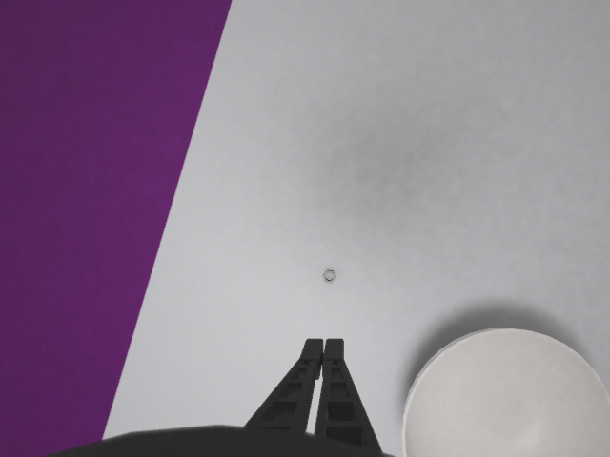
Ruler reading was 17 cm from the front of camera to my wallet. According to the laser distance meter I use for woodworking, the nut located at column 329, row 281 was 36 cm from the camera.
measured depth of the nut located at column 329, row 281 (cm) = 36
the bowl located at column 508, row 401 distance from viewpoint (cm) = 34.1
